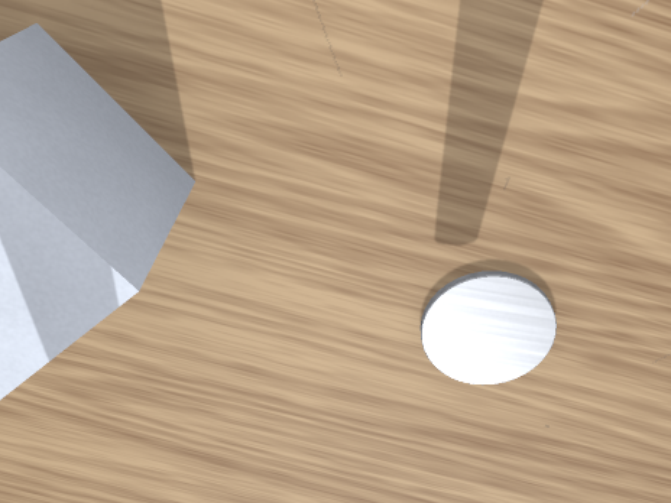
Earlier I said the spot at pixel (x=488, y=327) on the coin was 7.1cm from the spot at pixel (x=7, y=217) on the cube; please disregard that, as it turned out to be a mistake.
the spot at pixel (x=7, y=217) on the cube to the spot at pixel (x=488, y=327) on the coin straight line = 8.6cm.
